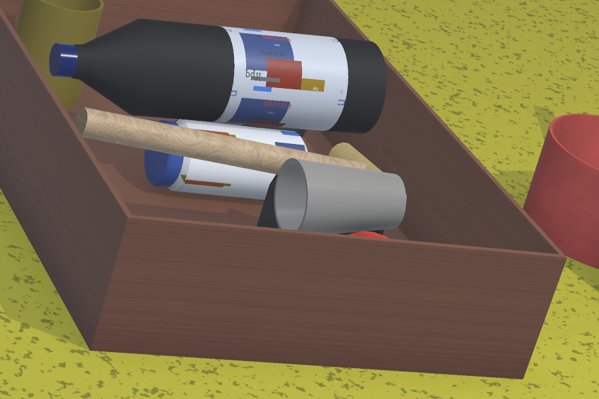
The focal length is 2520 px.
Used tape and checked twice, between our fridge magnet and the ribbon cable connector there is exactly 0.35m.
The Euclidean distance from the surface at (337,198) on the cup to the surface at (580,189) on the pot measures 0.37m.
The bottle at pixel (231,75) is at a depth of 2.27m.
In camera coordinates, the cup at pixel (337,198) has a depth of 2.13m.
